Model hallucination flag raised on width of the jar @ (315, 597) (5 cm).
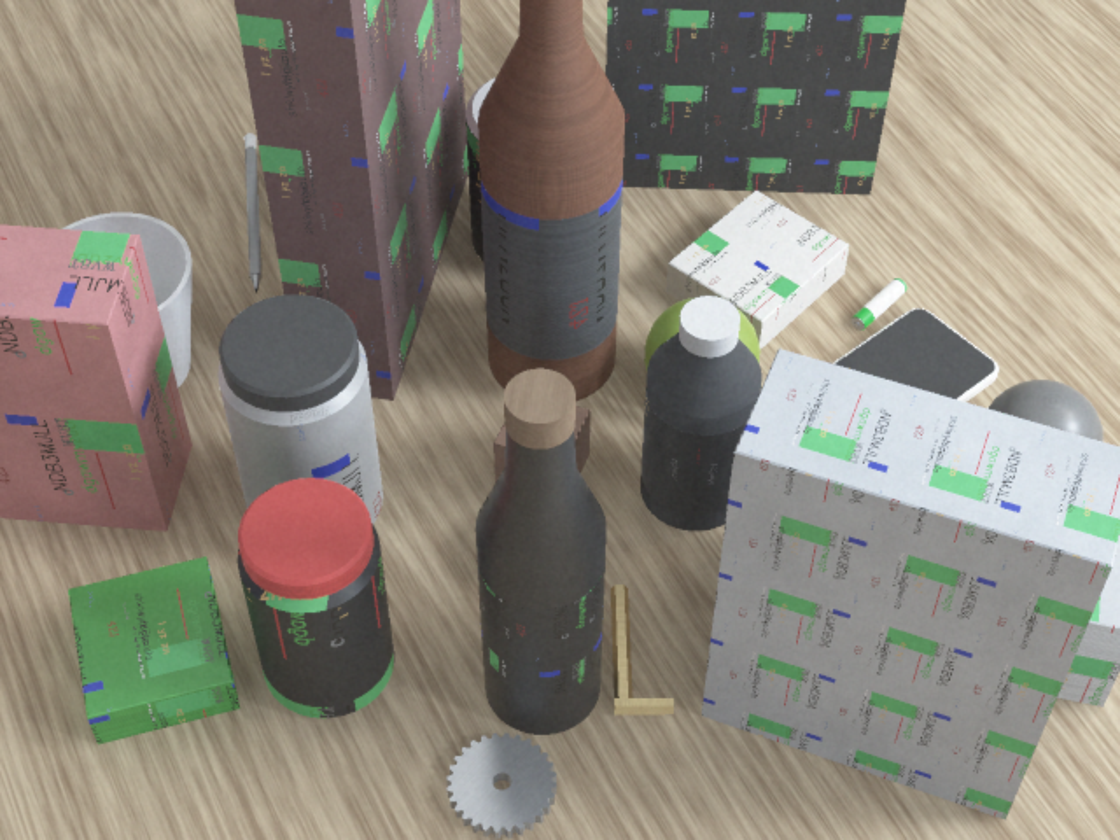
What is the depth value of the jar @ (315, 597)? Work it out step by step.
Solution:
Real size ~ 6.6 cm
Edges: (247, 607), (386, 588)
Size in the image = sqrt((386 - 247)**2 + (607 - 588)**2) = 140 px
Focal length ~ 1790 px
Distance = focal length * real size / size in the image = 1790 * 6.6 / 140 = 84.4 cm
